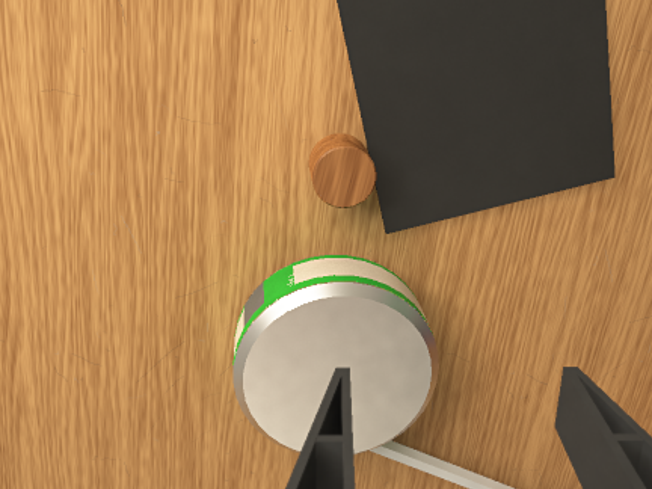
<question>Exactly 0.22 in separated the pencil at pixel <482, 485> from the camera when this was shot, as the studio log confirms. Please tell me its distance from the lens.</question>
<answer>Roughly 13.6 in. The 0.22 in figure must have the wrong number or unit.</answer>
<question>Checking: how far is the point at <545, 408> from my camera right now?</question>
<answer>13.4 in.</answer>
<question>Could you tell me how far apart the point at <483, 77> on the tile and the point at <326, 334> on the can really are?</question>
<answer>Approximately 4.6 in.</answer>
